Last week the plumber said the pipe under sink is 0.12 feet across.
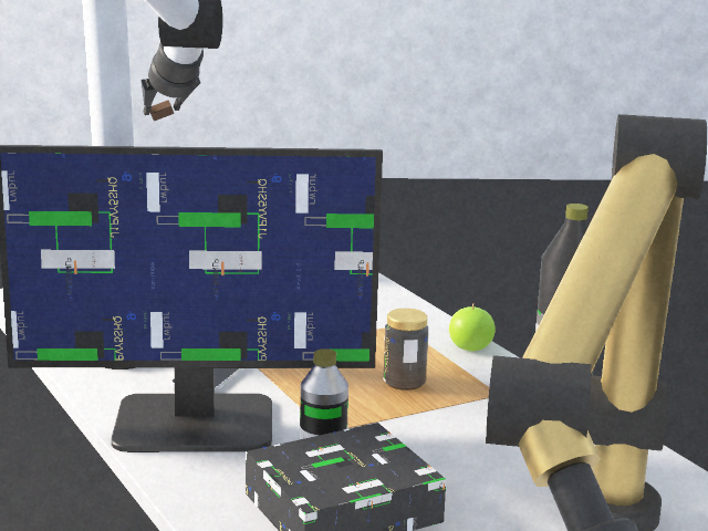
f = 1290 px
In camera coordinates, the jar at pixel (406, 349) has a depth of 6.3 feet.
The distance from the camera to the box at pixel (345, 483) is 5.1 feet.
